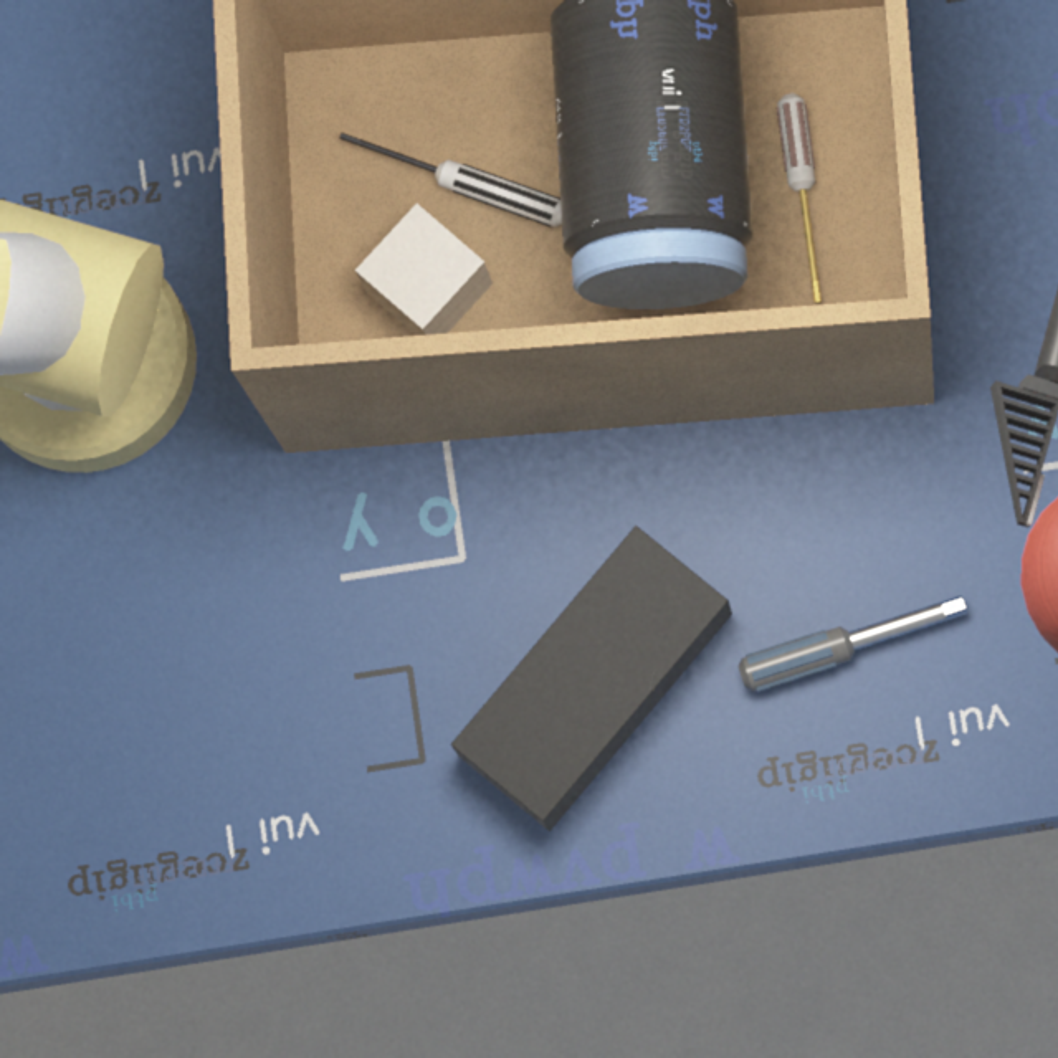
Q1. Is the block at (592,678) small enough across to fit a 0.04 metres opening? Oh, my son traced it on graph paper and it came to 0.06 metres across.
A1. no

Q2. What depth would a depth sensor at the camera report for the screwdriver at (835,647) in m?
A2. 2.29

